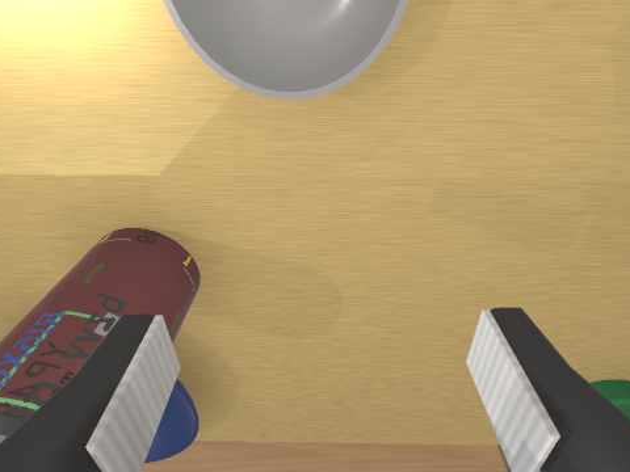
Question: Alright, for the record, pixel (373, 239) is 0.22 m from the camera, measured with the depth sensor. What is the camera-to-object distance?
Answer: That's 0.22 m.

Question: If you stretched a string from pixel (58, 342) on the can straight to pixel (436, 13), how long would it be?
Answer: 0.21 m

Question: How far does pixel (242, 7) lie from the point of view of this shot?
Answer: 0.15 m from the camera.

